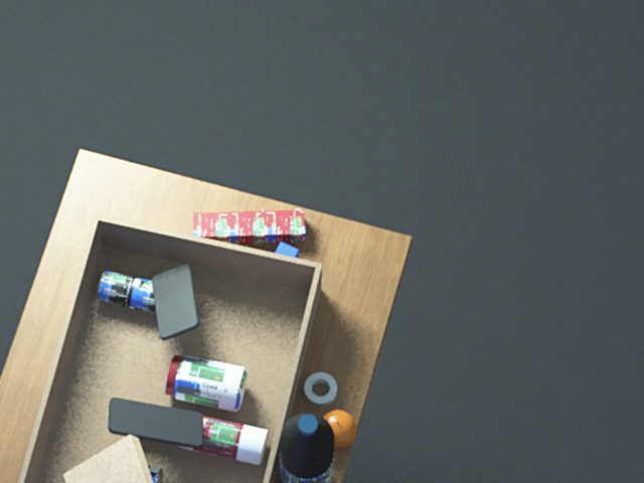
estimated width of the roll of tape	0.2 feet
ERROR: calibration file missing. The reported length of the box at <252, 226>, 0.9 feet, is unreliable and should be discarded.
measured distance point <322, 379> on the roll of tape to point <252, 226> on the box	1 foot
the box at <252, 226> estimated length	0.6 feet
